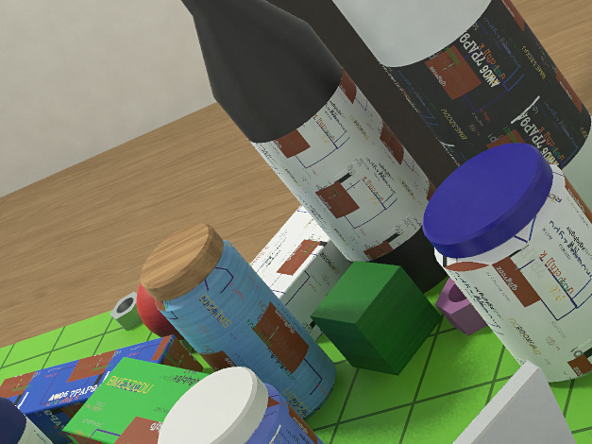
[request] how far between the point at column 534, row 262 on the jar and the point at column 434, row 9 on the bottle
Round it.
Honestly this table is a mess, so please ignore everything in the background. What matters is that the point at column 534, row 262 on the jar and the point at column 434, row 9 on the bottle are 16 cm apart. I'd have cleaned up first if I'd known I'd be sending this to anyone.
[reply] 16 cm
